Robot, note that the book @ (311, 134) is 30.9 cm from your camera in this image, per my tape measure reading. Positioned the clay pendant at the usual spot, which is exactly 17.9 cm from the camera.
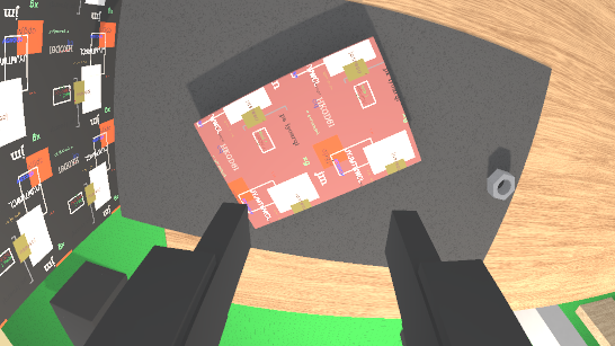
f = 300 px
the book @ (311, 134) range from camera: 30.9 cm.
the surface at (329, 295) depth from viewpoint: 42.4 cm.
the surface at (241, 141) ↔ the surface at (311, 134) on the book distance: 7.4 cm.
